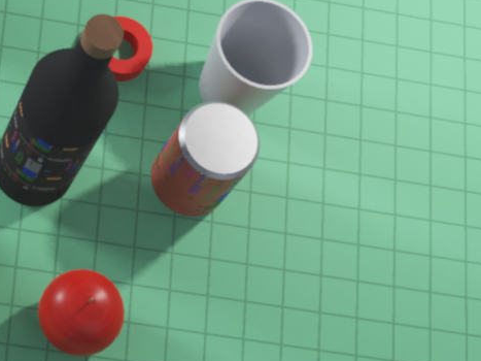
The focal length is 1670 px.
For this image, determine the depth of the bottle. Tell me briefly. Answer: 135 centimetres from the camera.
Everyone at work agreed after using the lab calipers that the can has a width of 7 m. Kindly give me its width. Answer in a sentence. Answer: It looks closer to 7 centimetres, so I'd double-check that 7 m.
